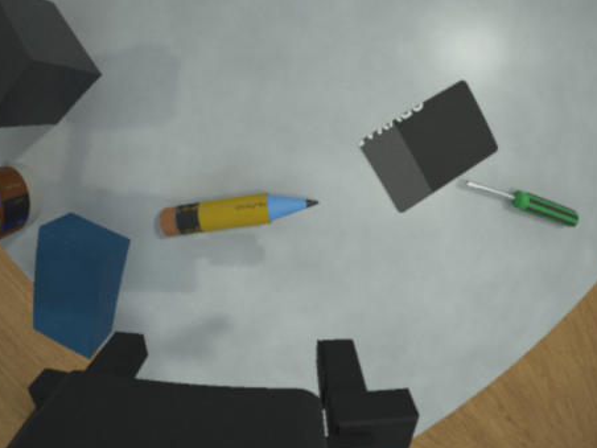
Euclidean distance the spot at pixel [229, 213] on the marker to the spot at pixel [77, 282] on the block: 0.11 m
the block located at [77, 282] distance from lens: 0.18 m
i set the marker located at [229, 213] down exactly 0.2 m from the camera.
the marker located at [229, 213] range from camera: 0.2 m
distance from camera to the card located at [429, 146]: 0.21 m
